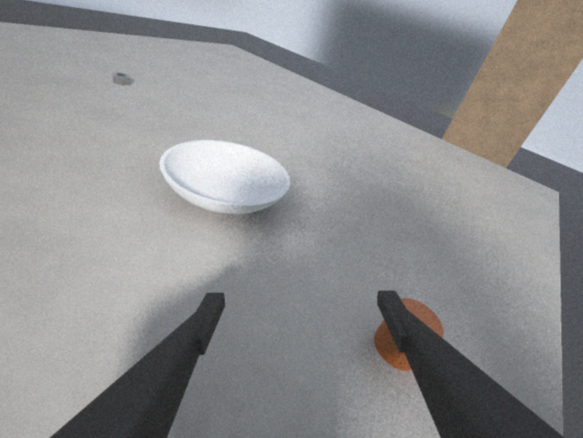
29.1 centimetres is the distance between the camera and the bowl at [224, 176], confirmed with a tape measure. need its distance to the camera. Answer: 29.1 centimetres.
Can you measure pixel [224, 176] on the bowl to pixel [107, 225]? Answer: 10.8 centimetres
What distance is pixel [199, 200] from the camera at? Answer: Depth: 22 centimetres.
